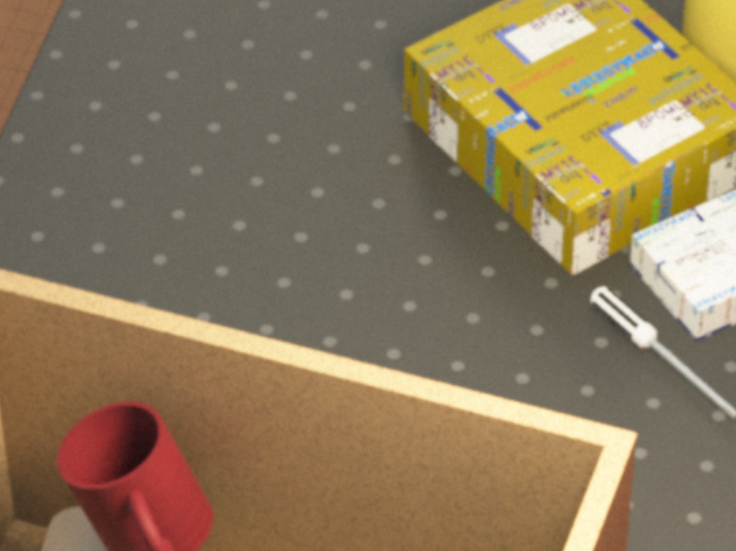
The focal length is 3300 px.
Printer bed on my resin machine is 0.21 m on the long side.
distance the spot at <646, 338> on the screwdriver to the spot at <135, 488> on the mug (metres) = 0.43
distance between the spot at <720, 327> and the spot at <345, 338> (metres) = 0.25
